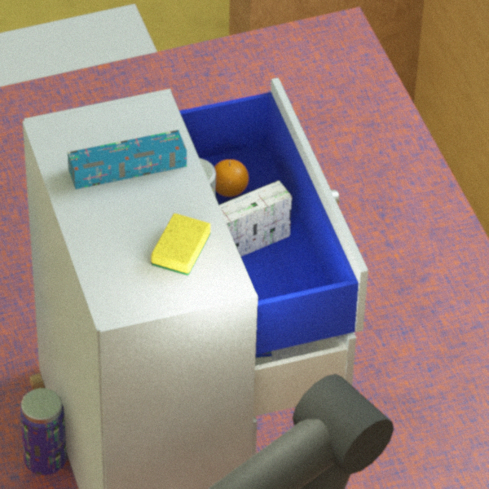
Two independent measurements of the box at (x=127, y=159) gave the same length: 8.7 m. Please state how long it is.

That 8.7 m doesn't fit this picture. I'd estimate 0.18 m.

